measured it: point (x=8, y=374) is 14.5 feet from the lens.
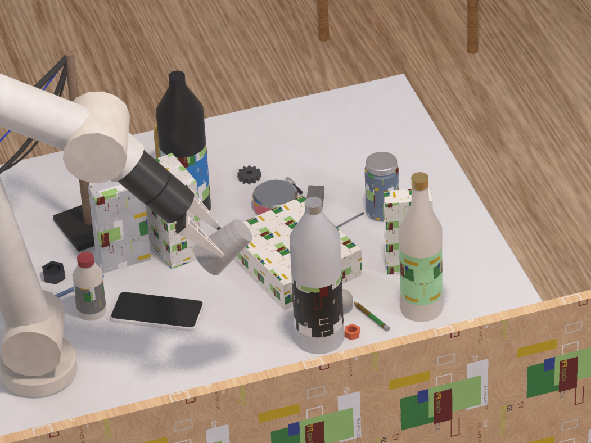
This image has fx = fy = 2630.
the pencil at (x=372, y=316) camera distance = 14.9 feet
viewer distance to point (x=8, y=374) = 14.5 feet
